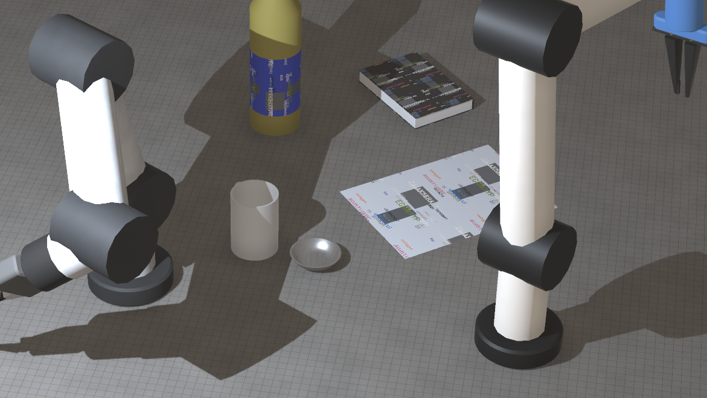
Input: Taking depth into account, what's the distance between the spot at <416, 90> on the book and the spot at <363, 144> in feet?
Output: 0.6 ft
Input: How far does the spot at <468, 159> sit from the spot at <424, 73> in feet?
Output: 0.8 ft
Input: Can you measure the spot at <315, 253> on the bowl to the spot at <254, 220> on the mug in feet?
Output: 0.4 ft
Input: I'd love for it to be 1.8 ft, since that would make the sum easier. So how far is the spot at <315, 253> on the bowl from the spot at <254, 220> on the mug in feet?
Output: 0.4 ft
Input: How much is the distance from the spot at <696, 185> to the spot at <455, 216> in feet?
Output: 1.4 ft
